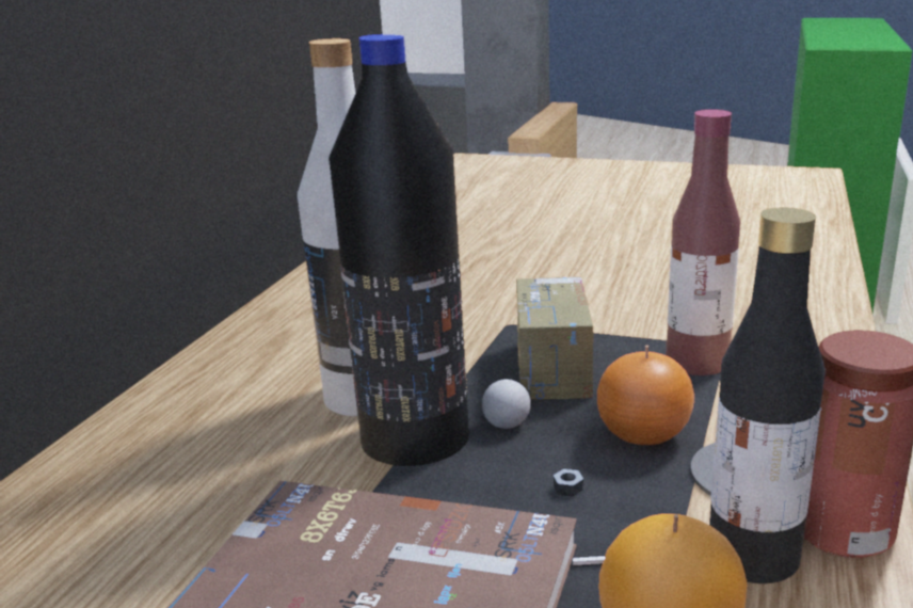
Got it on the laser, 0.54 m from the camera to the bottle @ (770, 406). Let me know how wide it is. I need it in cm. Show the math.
Depth = 54.0 cm (given)
Opposite edges: (719, 390), (821, 399)
Apparent size = √((821 − 719)² + (399 − 390)²) = 102 px
Focal length ≈ 920 px
Actual size = depth × apparent size / focal length = 54.0 × 102 / 920 = 6.0 cm
